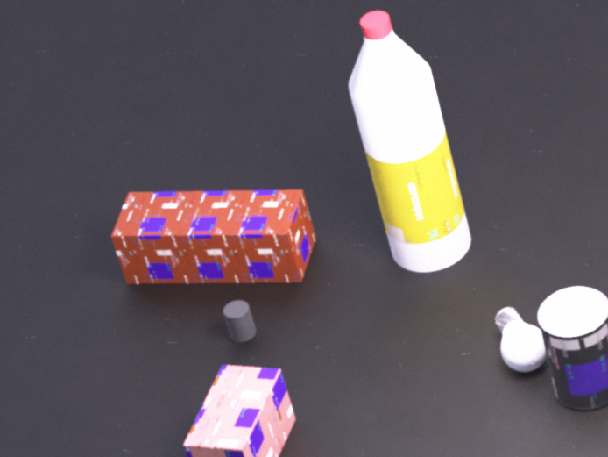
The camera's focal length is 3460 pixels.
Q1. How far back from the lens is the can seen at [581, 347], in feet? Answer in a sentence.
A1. The can seen at [581, 347] sits 11.5 ft from the camera.

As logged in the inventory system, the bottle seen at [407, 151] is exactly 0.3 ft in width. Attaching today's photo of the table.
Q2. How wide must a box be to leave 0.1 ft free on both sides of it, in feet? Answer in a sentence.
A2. Going by the figure you gave, it's 0.5 ft.

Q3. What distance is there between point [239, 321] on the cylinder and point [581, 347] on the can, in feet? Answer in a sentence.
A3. Measured point to point, point [239, 321] on the cylinder and point [581, 347] on the can are 1.5 ft apart.

